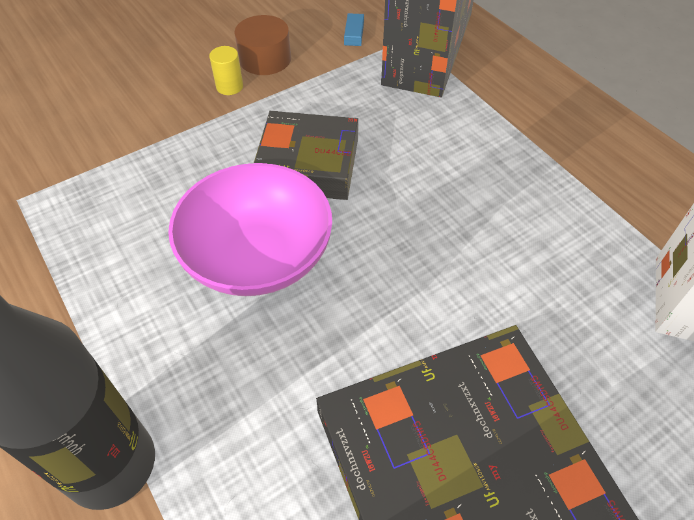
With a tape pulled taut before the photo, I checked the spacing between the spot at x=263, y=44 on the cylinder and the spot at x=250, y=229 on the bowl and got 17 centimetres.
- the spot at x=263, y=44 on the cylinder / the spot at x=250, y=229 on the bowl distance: 17 centimetres
